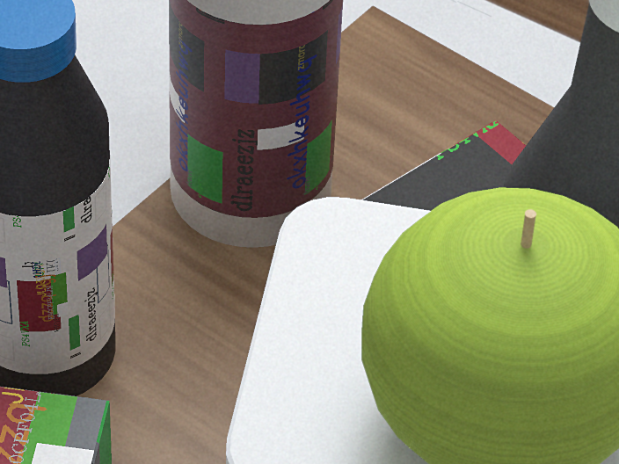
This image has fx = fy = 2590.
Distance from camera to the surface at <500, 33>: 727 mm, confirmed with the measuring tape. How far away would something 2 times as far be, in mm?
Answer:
1454
